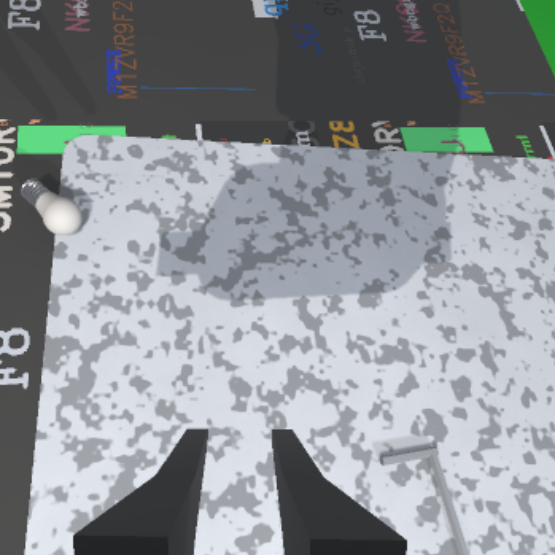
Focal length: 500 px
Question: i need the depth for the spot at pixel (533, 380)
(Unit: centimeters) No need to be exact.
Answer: 27cm

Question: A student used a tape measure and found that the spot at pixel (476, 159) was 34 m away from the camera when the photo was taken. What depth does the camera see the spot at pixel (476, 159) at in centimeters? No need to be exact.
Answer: Roughly 34cm. The 34 m figure must have the wrong number or unit.

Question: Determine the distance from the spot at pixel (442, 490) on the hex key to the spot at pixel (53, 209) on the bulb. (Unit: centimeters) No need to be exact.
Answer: 23cm

